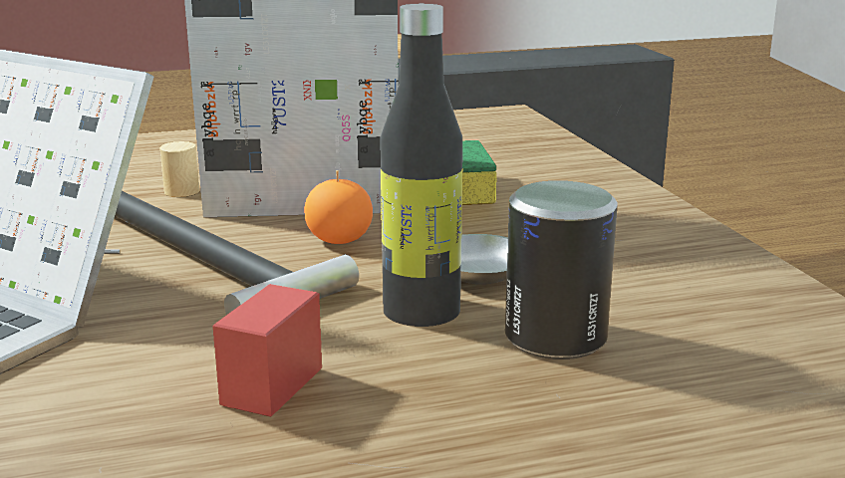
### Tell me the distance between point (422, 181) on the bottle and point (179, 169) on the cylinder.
15.5 inches

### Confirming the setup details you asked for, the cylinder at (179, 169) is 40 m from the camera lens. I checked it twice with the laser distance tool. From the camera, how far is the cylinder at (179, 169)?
I think there's been a mix-up: it looks like 40 inches, not 40 m.

